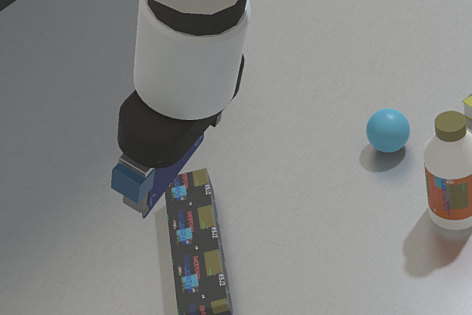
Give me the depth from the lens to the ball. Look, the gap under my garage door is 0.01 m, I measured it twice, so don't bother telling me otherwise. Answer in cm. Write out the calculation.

Actual size ≈ 4.7 cm
Opposite edges: (366, 130), (409, 130)
Apparent size = 409 − 366 = 43 px
Focal length ≈ 960 px
Distance from the camera = focal length × actual size / apparent size = 960 × 4.7 / 43 = 104.9 cm
